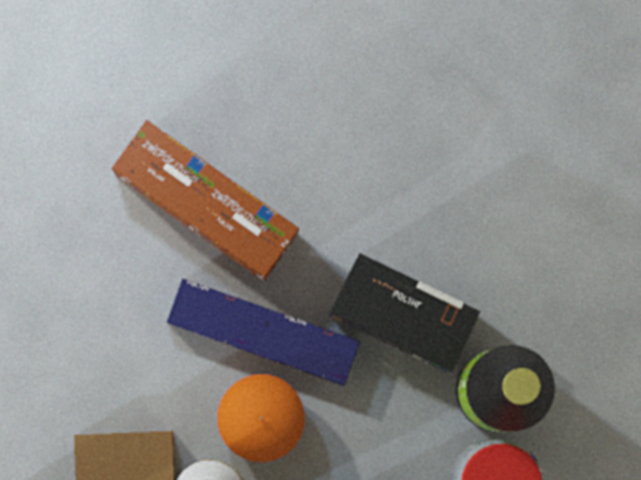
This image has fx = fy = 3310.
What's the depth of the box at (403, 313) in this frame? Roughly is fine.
3m
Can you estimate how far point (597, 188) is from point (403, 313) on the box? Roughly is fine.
0.2m
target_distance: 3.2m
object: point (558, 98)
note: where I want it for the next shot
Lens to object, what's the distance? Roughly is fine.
3.1m
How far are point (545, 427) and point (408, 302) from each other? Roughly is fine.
0.2m
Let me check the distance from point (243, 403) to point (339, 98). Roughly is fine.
0.3m
